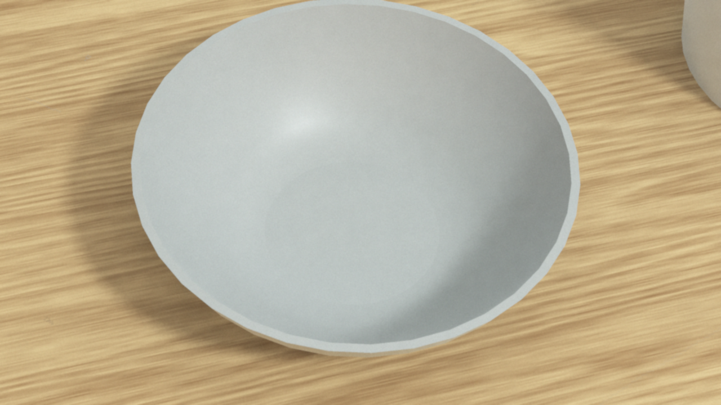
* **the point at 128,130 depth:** 52.6 cm
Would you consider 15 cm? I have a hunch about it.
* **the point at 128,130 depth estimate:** 52.6 cm
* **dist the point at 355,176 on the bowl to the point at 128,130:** 9.1 cm
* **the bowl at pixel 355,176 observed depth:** 51.2 cm
